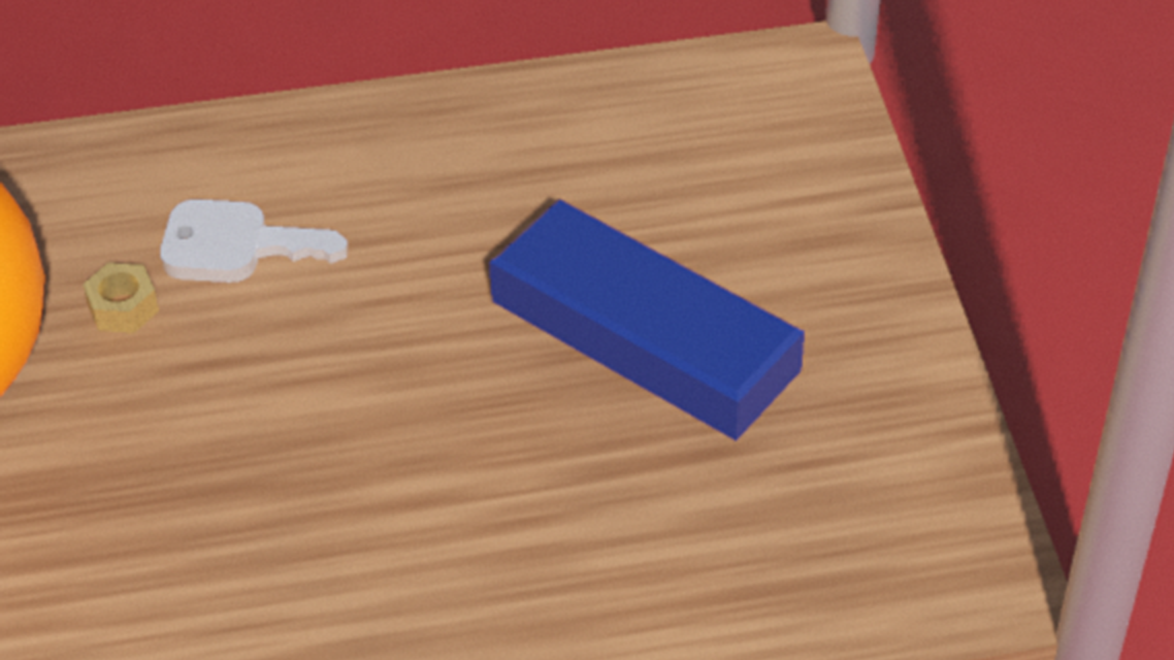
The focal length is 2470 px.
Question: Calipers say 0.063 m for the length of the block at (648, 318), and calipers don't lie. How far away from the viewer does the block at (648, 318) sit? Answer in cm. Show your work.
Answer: Real size ~ 6.3 cm, as given
Opposite edges: (514, 240), (781, 392)
Apparent size = sqrt((781 - 514)**2 + (392 - 240)**2) = 307 px
Distance = focal length * real size / apparent size = 2470 * 6.3 / 307 = 50.7 cm
